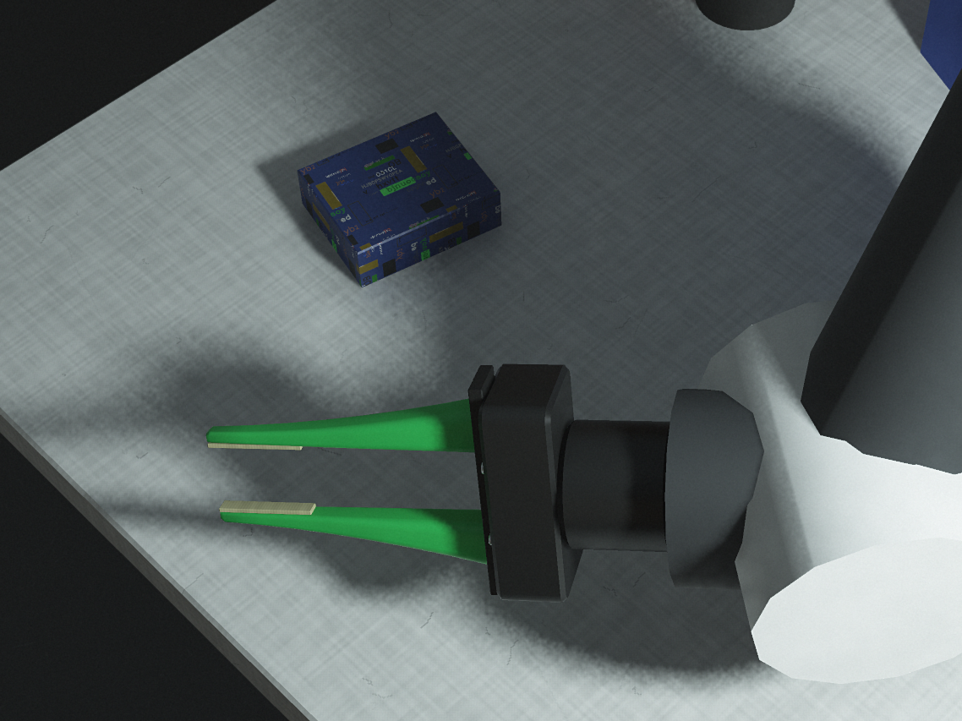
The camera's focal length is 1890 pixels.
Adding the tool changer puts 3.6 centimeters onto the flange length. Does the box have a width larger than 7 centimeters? Yes.
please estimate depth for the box 99.5 centimeters.
